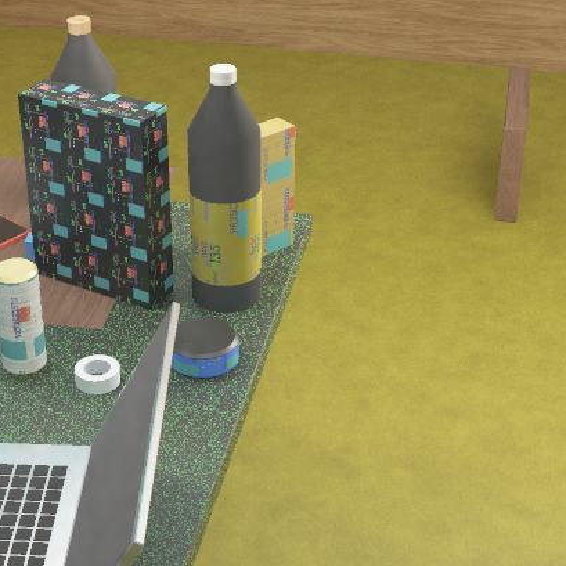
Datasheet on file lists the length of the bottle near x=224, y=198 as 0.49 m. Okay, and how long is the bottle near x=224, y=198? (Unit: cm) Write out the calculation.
Physical size ~ 49.0 cm (as stated)
Answer: 49.0 cm
